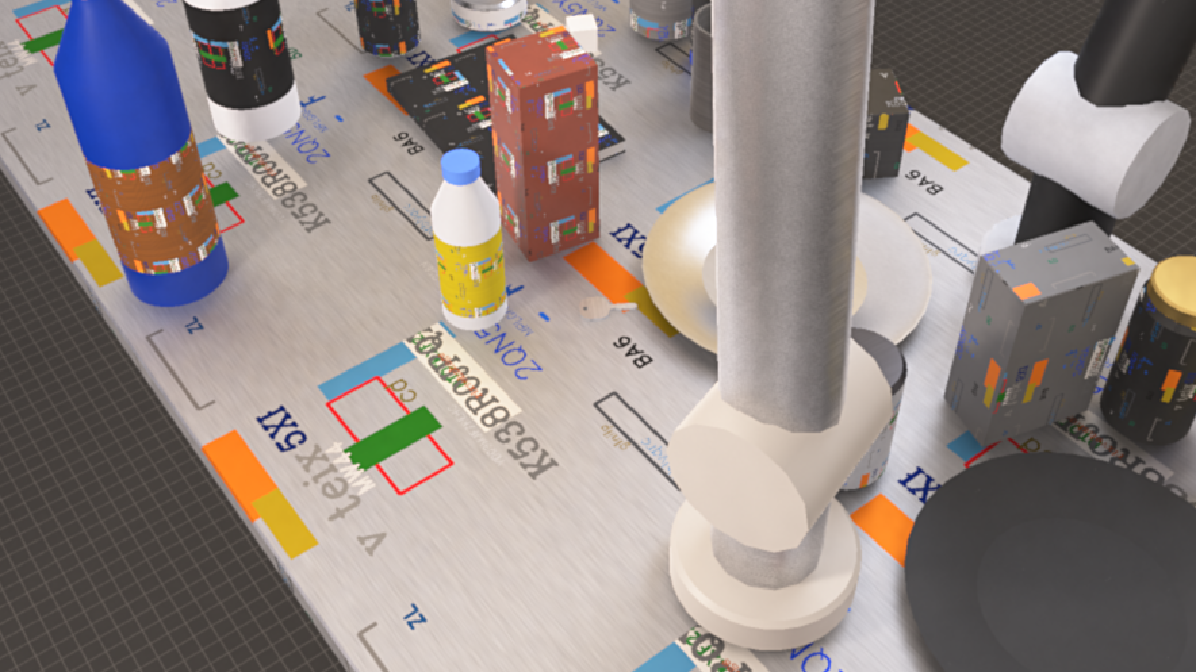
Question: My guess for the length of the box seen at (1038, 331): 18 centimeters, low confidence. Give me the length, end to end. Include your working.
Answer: Depth ≈ 100.1 cm
Opposite edges: (992, 443), (1073, 228)
Size in the image = √((1073 − 992)² + (443 − 228)²) = 230 px
Focal length ≈ 1320 px
Physical size = depth × size in the image ÷ focal length = 100.1 × 230 ÷ 1320 = 17.4 cm
